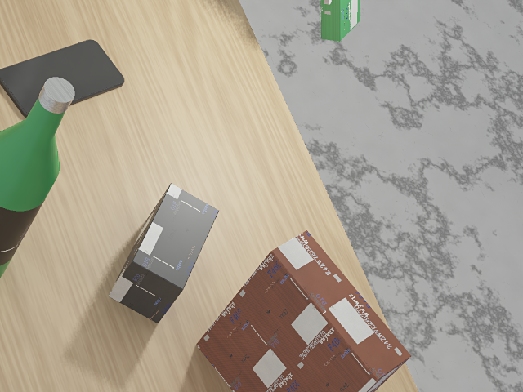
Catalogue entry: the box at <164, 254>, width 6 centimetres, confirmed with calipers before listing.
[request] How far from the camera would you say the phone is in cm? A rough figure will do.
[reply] 147 centimetres
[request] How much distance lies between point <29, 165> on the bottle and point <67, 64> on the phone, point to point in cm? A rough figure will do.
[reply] 33 centimetres
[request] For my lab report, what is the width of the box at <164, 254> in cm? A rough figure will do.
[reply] 6 centimetres
